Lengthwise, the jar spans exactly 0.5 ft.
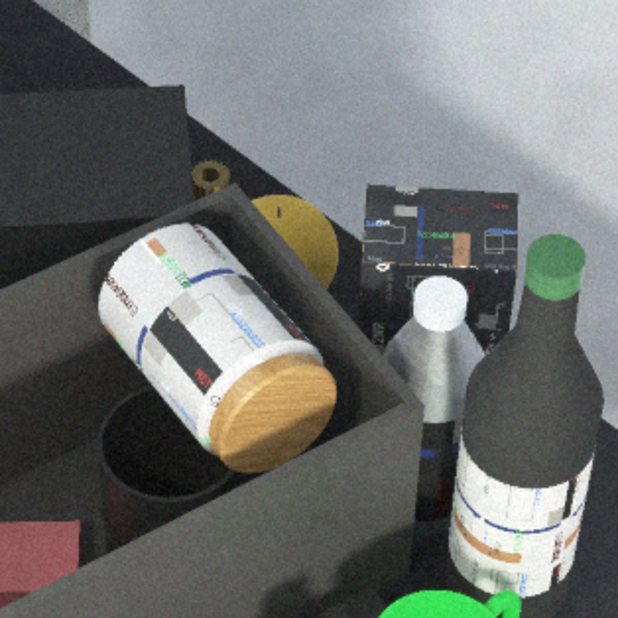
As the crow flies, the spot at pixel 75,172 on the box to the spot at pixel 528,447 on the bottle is 1.4 ft.
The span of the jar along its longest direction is 0.5 ft.
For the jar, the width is 0.3 ft.
